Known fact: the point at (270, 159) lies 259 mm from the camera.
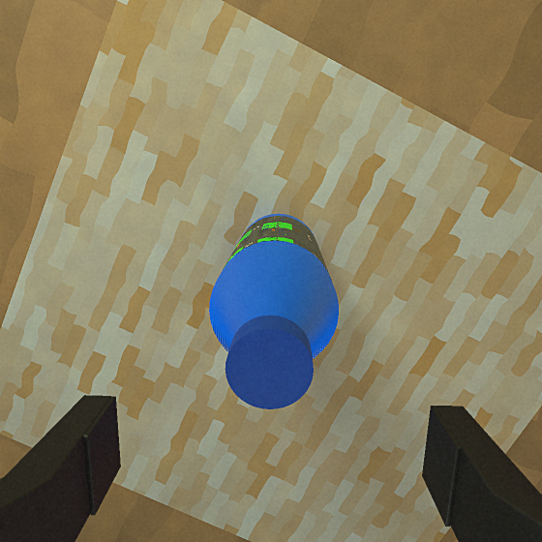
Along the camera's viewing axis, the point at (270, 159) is 259 mm out.
